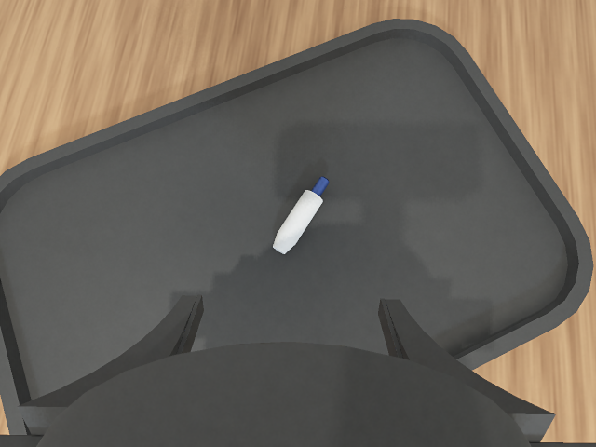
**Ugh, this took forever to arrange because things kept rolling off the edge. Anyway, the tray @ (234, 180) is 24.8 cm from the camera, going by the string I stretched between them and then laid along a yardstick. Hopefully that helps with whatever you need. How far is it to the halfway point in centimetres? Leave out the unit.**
12.4

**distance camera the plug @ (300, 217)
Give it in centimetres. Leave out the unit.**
22.8

